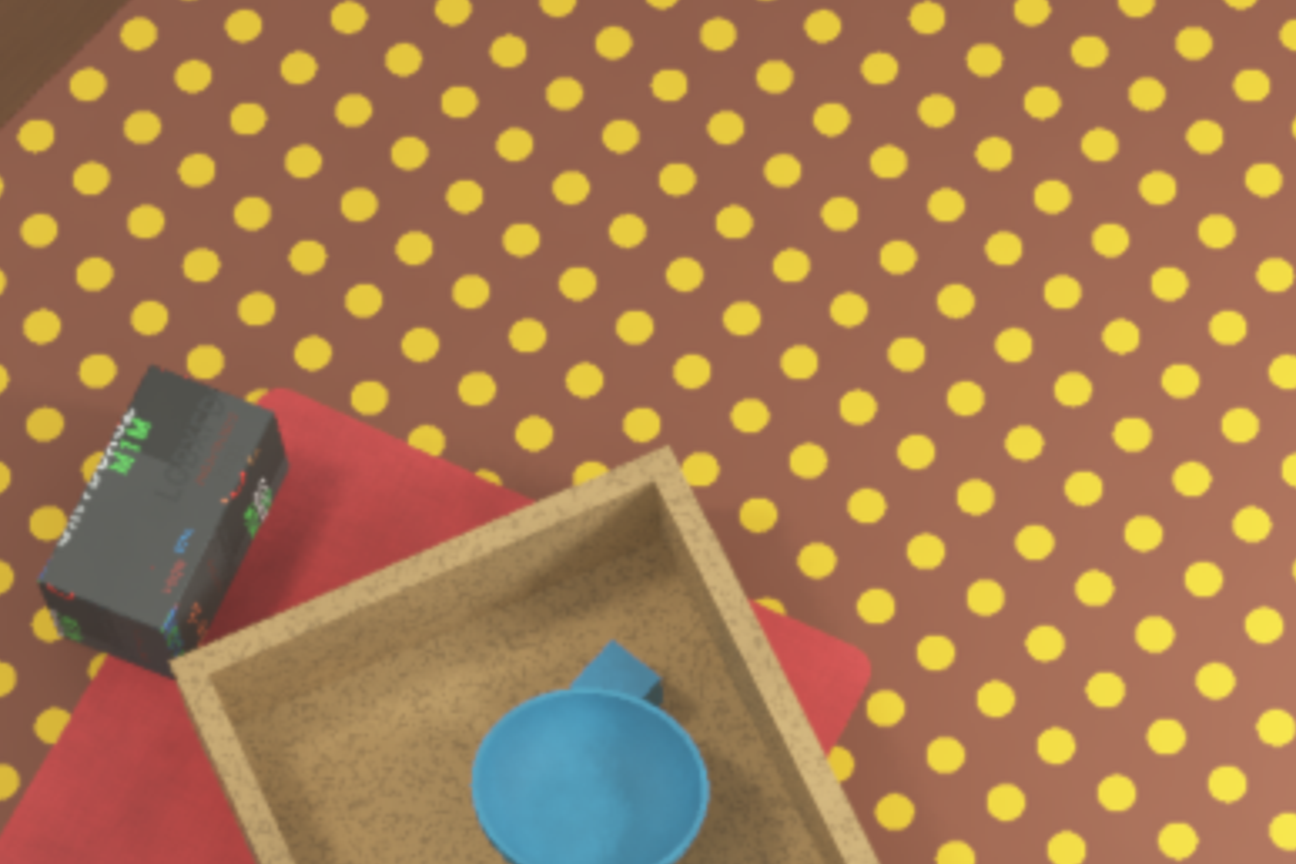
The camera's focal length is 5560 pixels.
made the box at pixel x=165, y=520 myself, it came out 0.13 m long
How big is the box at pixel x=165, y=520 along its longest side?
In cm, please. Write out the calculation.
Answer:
True size ≈ 13.0 cm (as stated)
Answer: 13.0 cm
